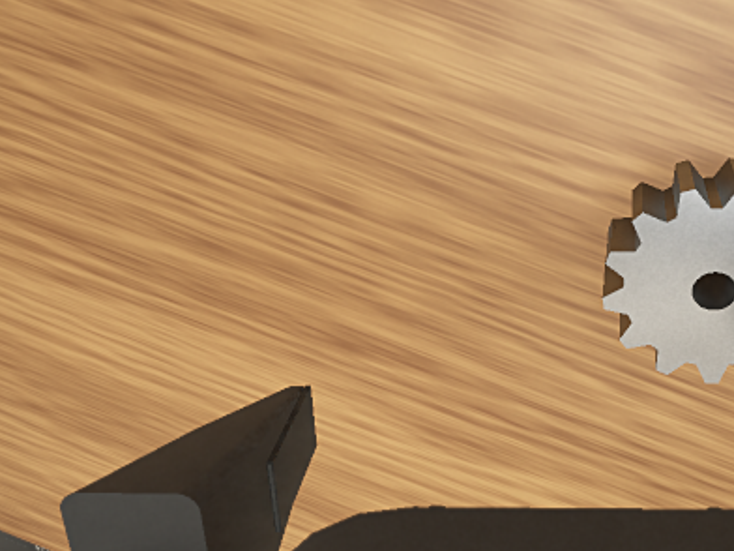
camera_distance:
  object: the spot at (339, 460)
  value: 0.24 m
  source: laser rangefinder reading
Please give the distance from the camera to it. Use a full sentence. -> The depth of the spot at (339, 460) is 0.24 m.
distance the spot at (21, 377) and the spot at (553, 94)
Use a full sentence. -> The segment joining the spot at (21, 377) and the spot at (553, 94) has a length of 0.215 m.
